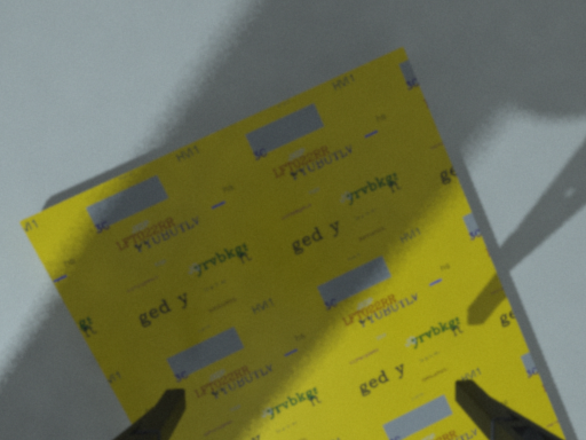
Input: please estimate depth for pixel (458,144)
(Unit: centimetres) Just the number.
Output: 16.6
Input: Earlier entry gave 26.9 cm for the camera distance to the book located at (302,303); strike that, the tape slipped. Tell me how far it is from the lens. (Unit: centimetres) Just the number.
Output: 15.6
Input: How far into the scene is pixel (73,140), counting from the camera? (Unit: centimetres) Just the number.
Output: 16
